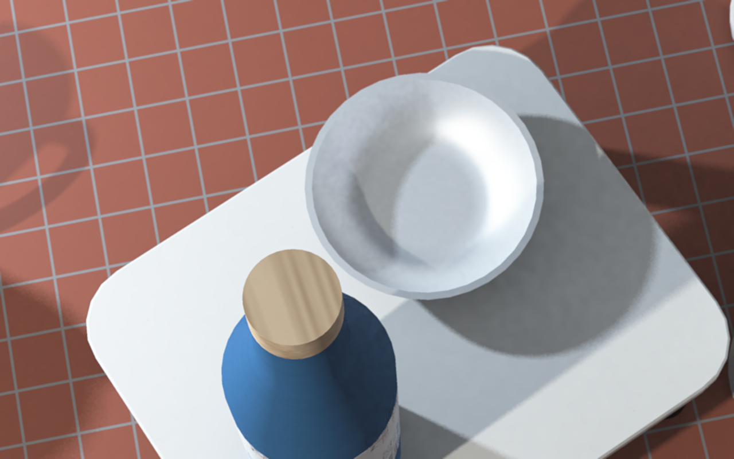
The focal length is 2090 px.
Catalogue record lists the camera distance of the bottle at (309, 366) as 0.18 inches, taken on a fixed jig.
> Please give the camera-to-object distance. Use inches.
About 26 inches, going by the photo. Is 0.18 inches a typo?
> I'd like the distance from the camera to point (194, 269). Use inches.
34 inches
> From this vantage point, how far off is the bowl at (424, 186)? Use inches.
34 inches
